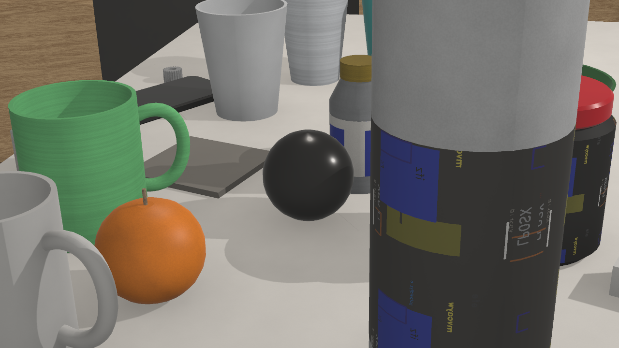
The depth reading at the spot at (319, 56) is 900 mm.
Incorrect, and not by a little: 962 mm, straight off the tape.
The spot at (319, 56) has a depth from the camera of 962 mm.
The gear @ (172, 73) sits 992 mm from the camera.
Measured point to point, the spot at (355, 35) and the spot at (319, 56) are 247 mm apart.
